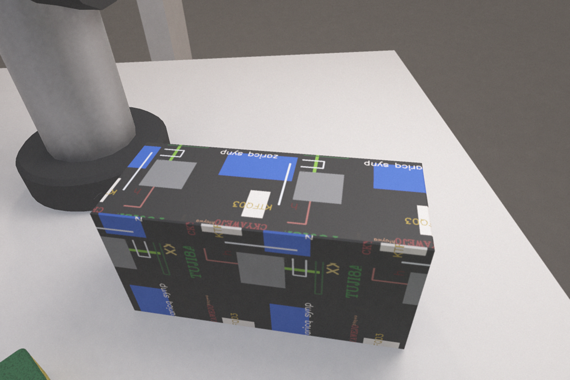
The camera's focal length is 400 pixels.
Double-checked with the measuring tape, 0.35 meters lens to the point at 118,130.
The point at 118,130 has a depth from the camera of 0.35 meters.
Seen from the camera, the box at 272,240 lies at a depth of 0.2 meters.
